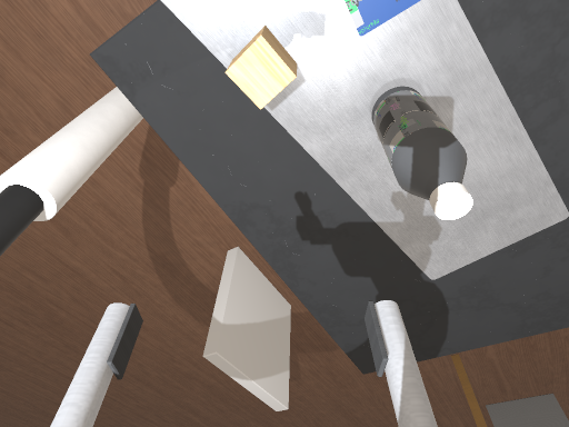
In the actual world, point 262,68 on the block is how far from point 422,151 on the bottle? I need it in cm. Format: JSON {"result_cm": 18.3}
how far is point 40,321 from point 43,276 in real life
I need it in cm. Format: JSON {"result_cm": 51.3}
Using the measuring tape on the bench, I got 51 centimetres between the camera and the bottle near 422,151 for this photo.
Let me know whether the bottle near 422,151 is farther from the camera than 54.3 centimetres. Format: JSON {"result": false}
